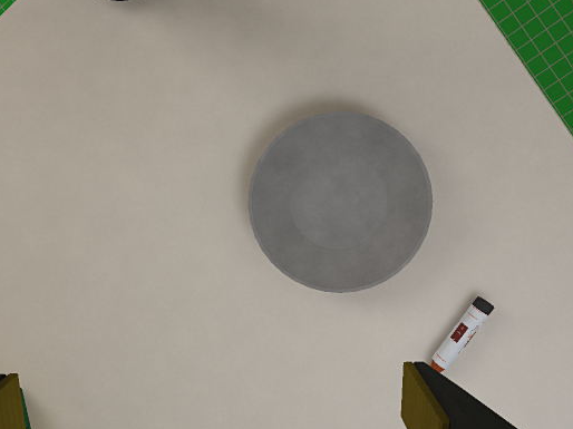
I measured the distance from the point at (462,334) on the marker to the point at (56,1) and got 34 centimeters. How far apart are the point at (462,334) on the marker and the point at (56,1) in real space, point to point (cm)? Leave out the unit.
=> 34
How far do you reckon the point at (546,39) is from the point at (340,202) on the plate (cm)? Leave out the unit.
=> 84
